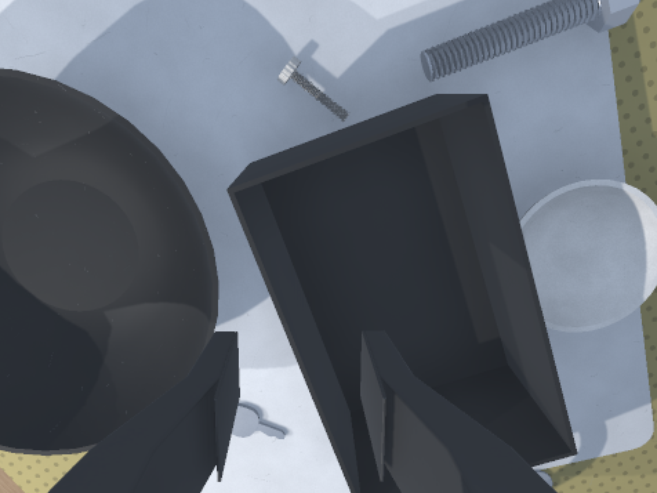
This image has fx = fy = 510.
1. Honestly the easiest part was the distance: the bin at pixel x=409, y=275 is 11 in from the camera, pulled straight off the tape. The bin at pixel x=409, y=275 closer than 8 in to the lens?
No.
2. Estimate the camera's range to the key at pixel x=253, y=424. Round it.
12 in.
